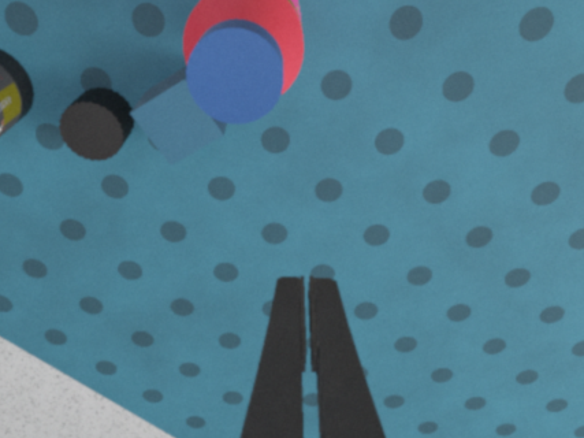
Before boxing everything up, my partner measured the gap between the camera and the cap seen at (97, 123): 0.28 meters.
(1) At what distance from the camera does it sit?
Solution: 0.28 meters
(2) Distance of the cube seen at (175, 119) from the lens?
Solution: 0.268 meters
